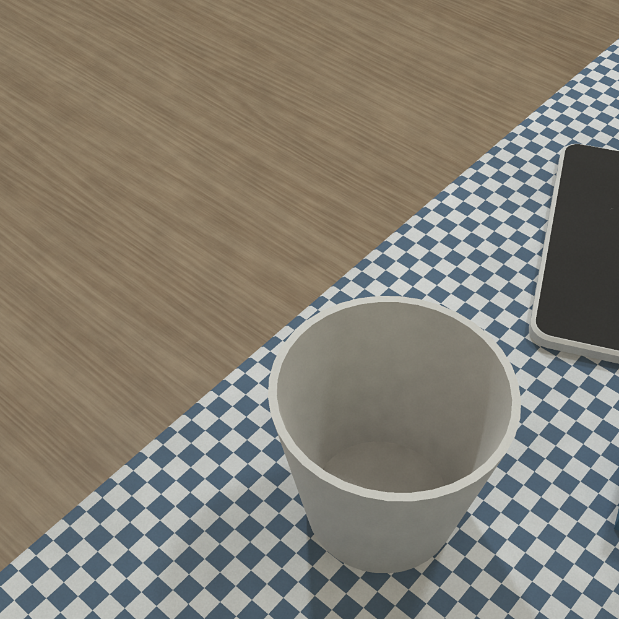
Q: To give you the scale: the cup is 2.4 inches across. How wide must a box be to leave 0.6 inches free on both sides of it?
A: 3.6 inches
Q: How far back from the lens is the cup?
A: roughly 11.1 inches
